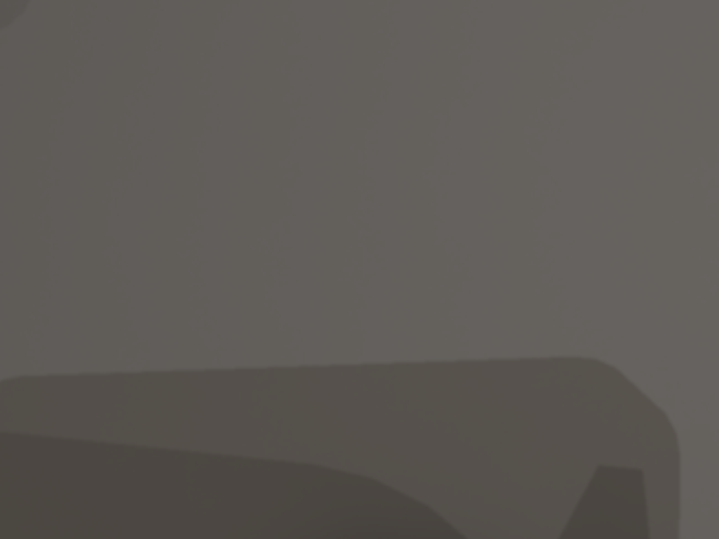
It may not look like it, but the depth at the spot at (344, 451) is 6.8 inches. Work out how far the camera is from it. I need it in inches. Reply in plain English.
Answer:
That's 6.8 inches.
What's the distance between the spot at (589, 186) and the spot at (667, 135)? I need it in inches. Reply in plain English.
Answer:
I get 0.4 inches.
